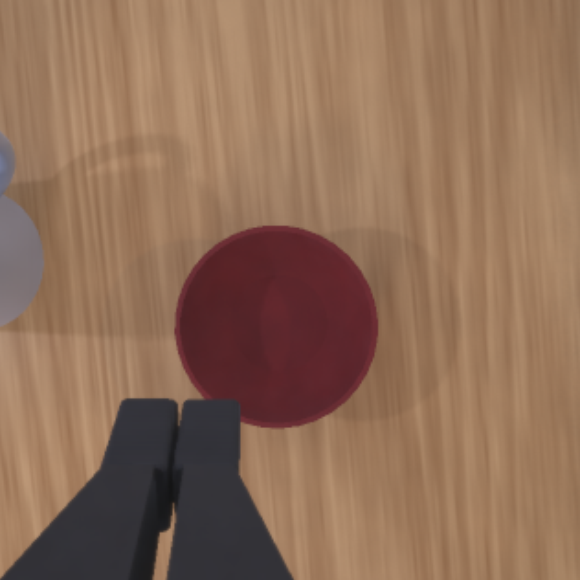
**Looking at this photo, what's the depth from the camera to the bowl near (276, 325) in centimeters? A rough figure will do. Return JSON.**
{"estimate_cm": 35}

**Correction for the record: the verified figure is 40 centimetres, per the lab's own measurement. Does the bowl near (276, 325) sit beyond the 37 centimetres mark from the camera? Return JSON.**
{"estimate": true}

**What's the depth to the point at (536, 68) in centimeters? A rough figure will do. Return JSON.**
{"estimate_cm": 39}

